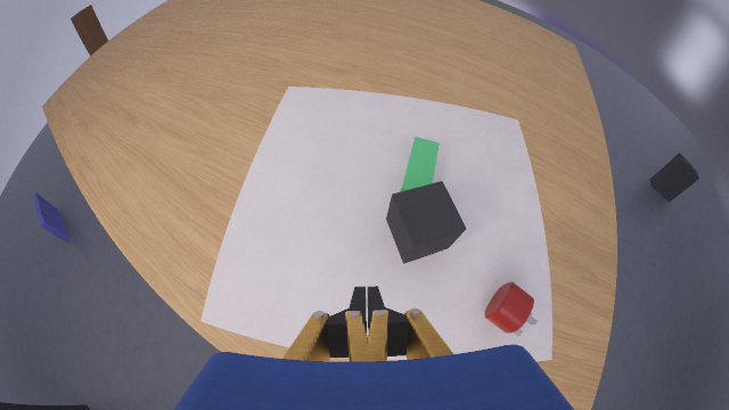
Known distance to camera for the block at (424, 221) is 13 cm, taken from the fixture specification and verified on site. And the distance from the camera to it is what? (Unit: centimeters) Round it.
13 cm
